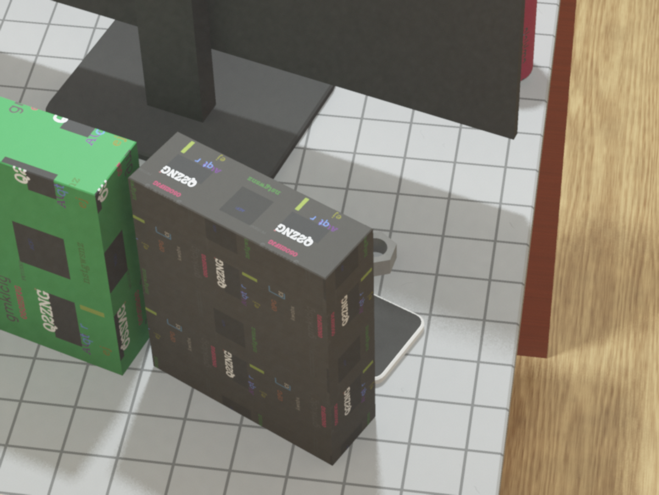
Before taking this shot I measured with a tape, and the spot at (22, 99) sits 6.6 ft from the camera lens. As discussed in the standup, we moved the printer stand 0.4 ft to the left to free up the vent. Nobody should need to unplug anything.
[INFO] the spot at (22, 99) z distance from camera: 6.6 ft
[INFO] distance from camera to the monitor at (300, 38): 6.1 ft
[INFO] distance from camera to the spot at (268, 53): 6.2 ft
